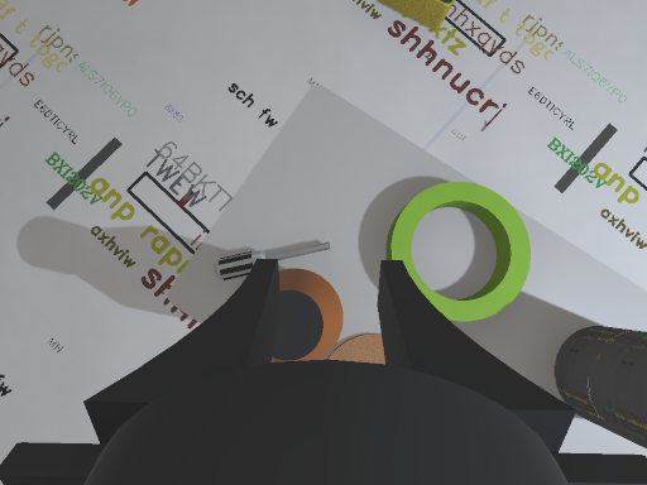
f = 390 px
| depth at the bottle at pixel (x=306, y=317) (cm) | 17.1 |
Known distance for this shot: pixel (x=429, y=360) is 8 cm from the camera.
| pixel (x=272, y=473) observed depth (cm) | 3.6 |
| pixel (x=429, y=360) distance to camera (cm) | 8 |
